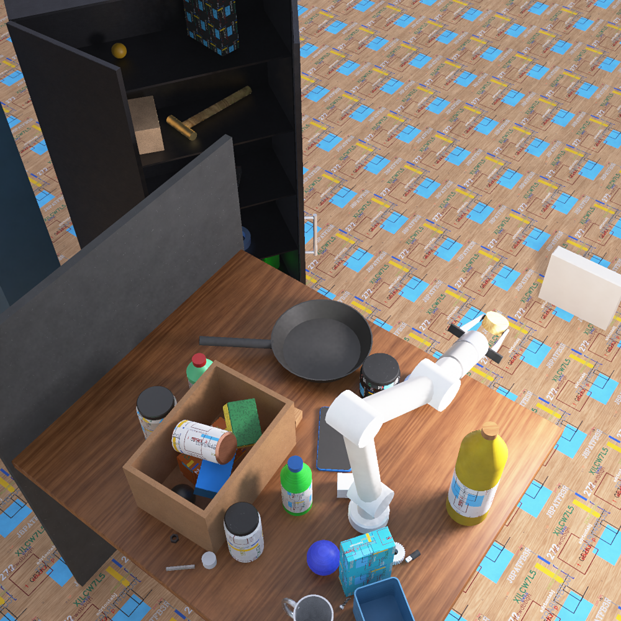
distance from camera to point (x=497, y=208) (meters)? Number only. 3.29
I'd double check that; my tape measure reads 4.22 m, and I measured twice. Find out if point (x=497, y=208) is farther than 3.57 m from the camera yes
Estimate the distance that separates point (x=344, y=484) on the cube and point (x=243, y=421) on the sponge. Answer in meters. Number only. 0.32
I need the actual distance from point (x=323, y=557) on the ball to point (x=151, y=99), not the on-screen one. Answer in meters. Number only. 1.84
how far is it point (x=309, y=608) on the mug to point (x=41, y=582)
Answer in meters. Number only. 1.47
